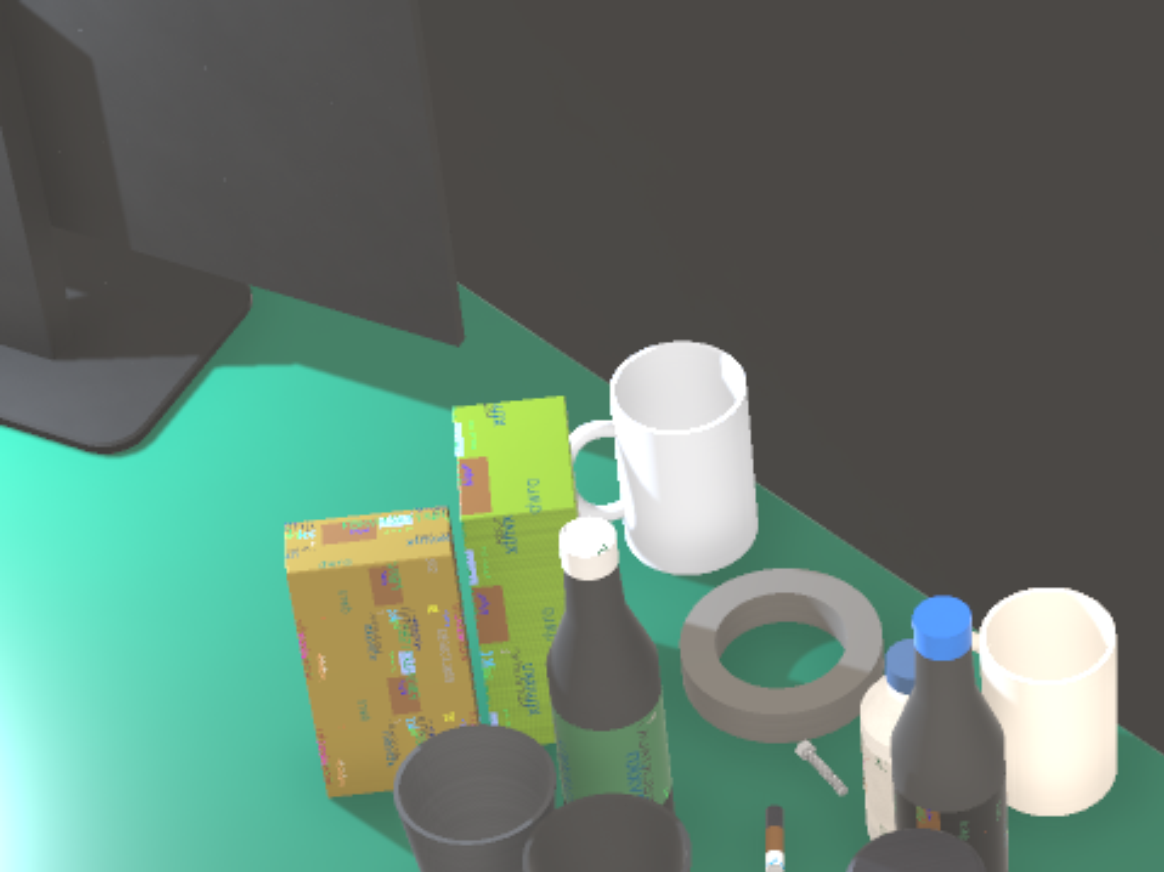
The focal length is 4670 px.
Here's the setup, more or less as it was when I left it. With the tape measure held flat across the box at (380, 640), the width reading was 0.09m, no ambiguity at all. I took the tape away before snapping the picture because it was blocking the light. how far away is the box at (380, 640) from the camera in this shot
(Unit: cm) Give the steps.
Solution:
Actual size = 9.0 cm (given)
Opposite edges: (304, 661), (468, 637)
Apparent size = √((468 − 304)² + (661 − 637)²) = 166 px
Depth = focal length × actual size / apparent size = 4670 × 9.0 / 166 = 253.2 cm
